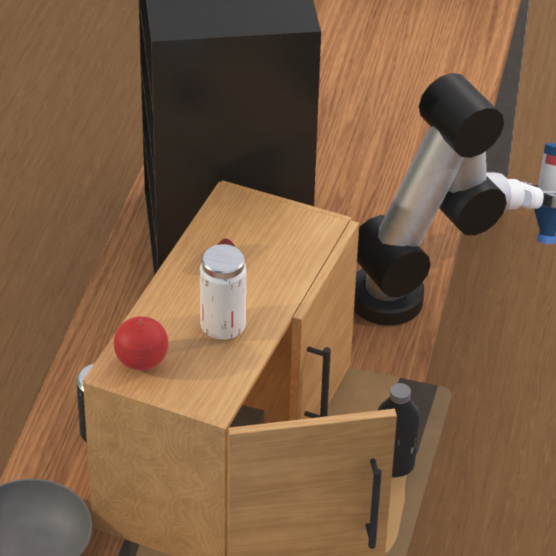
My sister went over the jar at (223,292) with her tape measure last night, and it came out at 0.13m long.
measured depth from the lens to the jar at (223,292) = 2.57m
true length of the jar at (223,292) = 0.13m
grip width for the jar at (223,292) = 0.06m
